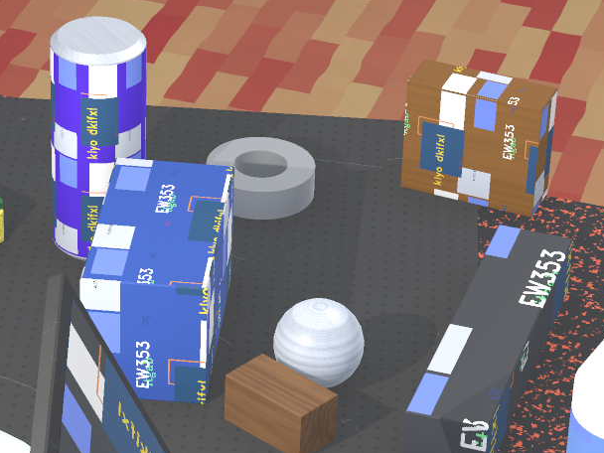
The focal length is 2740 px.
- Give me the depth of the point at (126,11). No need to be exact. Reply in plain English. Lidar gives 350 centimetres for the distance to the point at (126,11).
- 350 centimetres, as you mentioned.
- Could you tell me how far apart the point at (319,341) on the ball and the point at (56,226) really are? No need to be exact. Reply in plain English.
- I get 21 centimetres.
